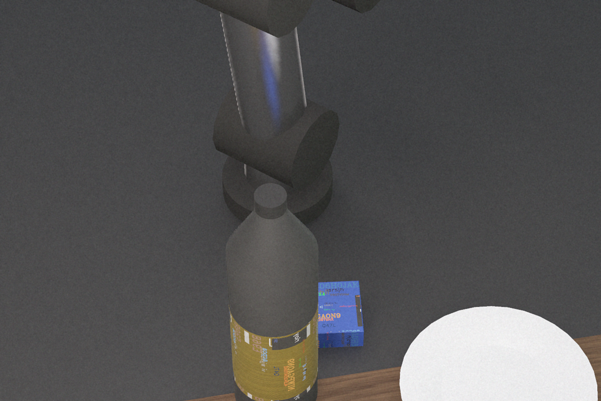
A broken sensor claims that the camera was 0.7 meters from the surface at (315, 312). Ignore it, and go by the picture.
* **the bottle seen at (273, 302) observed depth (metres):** 1.43
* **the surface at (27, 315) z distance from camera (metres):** 1.69
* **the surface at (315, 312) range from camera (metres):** 1.49
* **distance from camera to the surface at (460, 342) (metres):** 1.65
